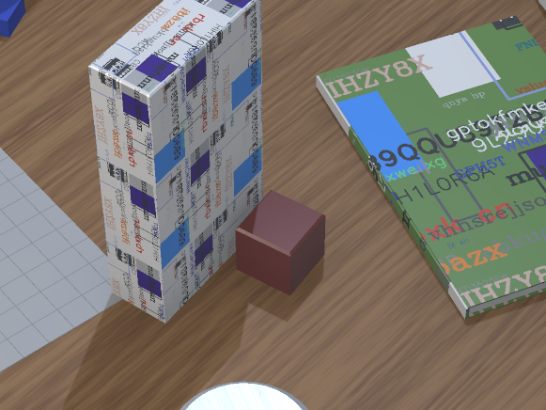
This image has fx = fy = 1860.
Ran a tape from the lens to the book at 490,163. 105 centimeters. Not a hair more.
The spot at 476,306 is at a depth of 98.5 centimeters.
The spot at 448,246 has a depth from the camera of 100.8 centimeters.
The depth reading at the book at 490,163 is 105 centimeters.
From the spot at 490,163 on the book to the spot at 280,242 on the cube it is 14.6 centimeters.
